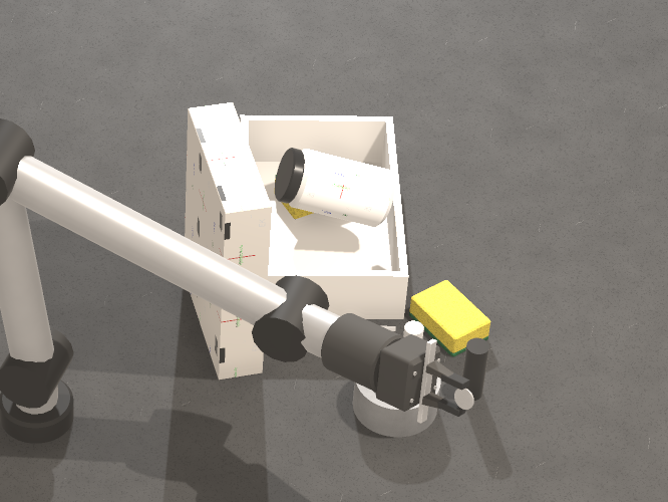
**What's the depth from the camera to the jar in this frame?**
3.16 m

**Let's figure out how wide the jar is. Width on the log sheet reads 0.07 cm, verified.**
Roughly 0.07 m. The 0.07 cm figure must have the wrong number or unit.

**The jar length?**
0.15 m

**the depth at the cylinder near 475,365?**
3.04 m

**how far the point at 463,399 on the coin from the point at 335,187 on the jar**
0.49 m

